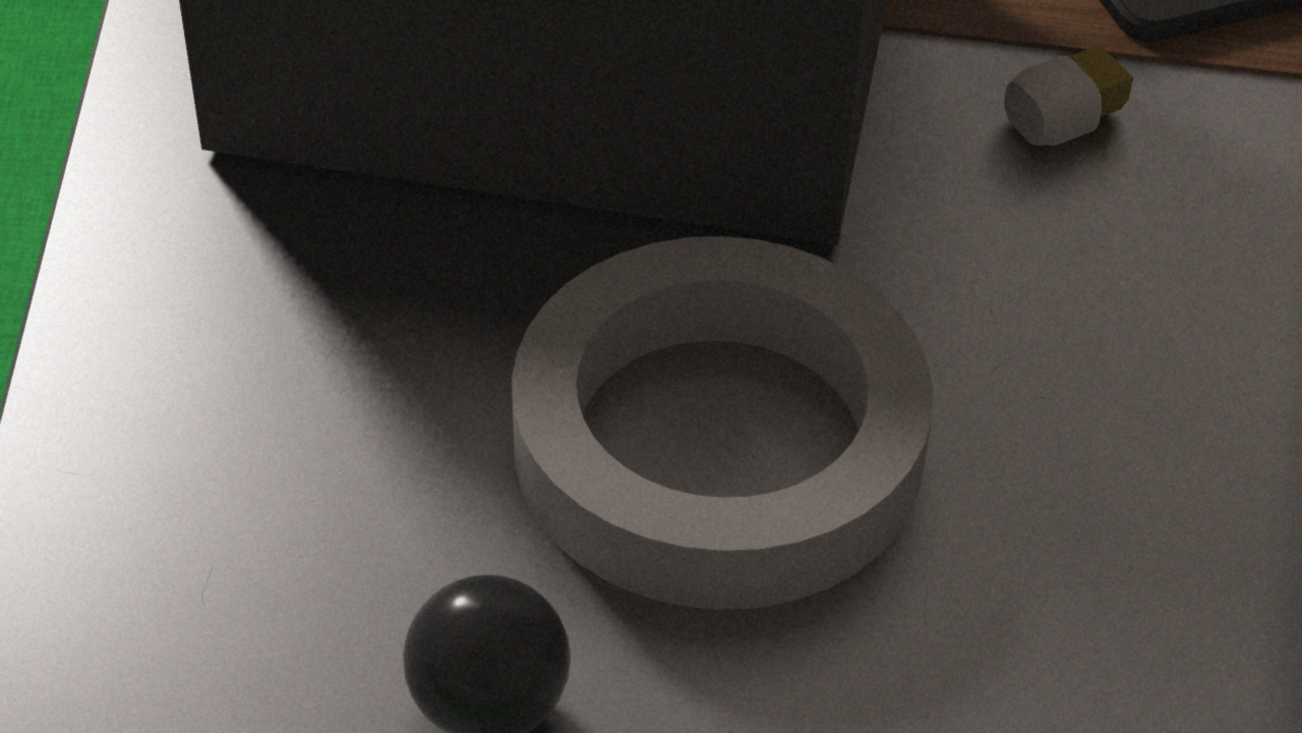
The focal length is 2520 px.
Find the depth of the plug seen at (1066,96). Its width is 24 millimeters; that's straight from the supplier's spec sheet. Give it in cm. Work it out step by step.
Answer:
True size ≈ 2.4 cm (as stated)
Edges: (1055, 58), (1084, 133)
Size in the image = √((1084 - 1055)² + (133 - 58)²) = 80 px
Distance = focal length · true size / size in the image = 2520 · 2.4 / 80 = 75.6 cm
